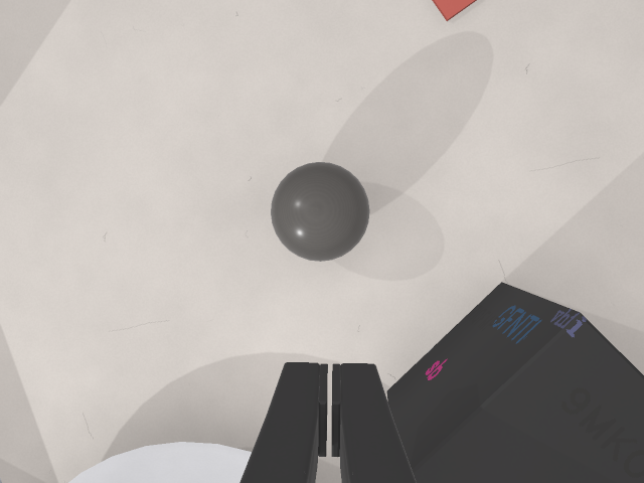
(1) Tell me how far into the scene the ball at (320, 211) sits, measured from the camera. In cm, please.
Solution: 19.4
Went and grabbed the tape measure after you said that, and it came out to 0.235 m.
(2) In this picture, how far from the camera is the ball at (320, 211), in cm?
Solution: 23.5
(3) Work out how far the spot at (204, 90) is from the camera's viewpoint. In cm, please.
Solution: 28.5
